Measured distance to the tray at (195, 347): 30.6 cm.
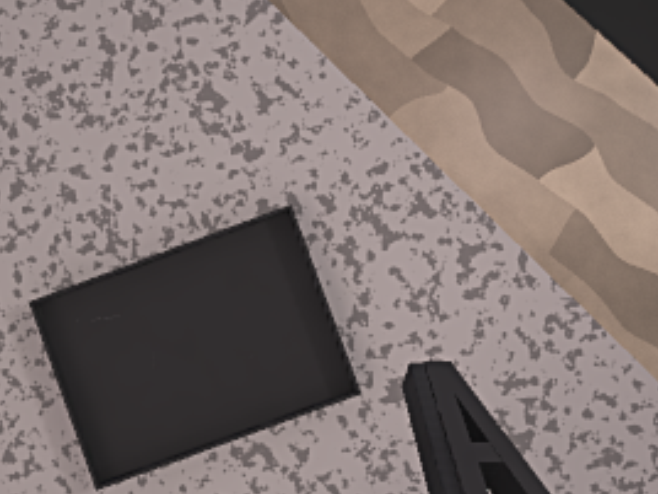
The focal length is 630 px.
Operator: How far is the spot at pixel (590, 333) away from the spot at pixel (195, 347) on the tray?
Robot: Approximately 19.7 cm
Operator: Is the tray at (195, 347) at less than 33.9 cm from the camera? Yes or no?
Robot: Yes
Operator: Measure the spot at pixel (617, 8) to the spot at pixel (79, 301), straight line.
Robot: Approximately 101.5 cm
